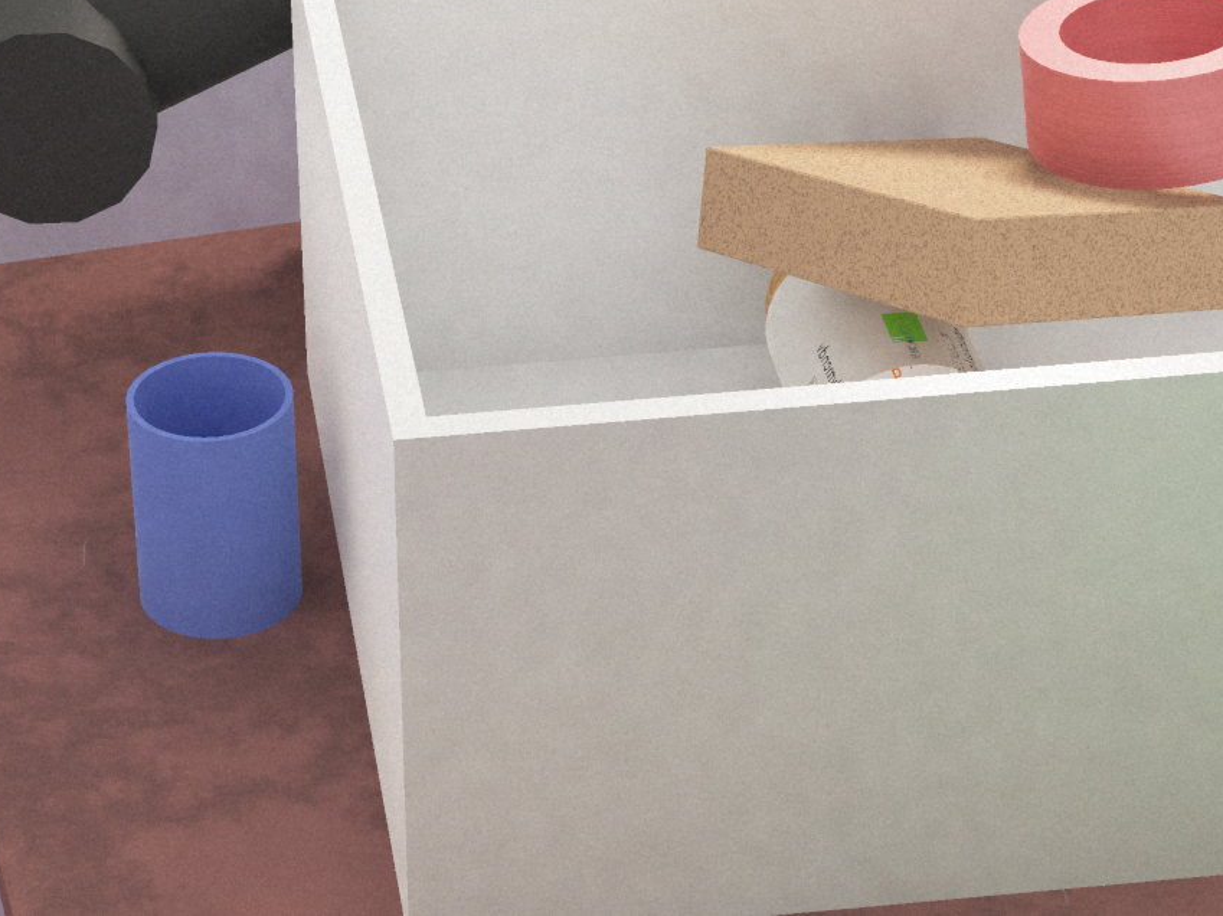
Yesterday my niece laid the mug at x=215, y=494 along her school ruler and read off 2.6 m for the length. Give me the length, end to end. 2.6 m can't be right. It looks like about 0.12 m.
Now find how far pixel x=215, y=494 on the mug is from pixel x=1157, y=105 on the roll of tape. 0.4 m
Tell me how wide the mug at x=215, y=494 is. 0.07 m
